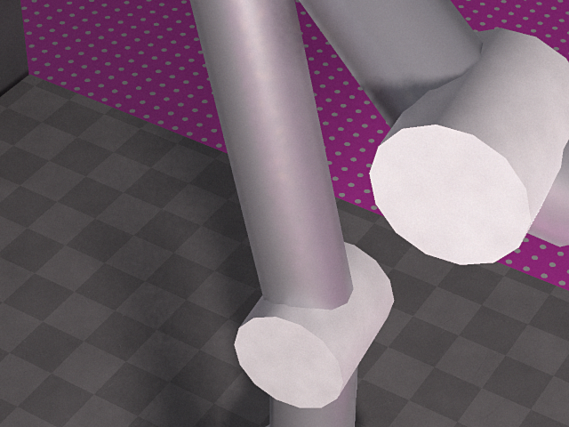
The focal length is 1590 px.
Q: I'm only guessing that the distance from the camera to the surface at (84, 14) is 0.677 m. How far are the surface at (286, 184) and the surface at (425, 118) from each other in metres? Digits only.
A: 0.292
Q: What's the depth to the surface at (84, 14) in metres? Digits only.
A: 3.144
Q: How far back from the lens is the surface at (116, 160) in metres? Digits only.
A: 1.644
